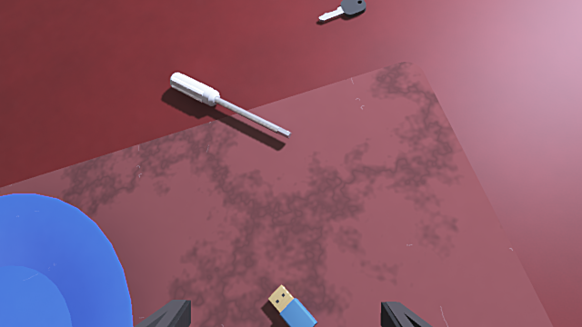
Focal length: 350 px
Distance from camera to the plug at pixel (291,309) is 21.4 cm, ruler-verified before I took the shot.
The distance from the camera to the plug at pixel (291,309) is 21.4 cm.
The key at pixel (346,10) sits 30.6 cm from the camera.
